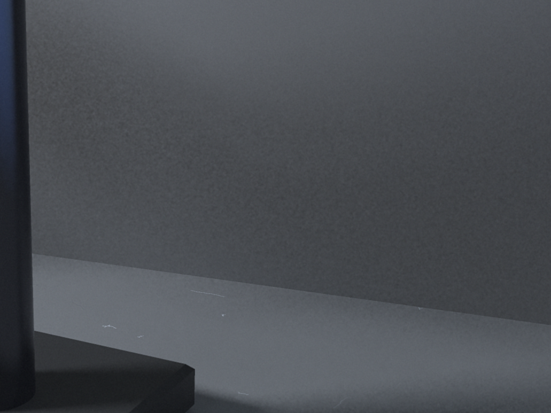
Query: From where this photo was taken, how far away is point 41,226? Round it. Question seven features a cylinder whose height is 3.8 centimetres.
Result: It's about 46 centimetres away.
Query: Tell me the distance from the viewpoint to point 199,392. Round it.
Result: Point 199,392 sits about 36 centimetres away.
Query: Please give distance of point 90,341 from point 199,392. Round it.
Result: That's roughly 5 centimetres.
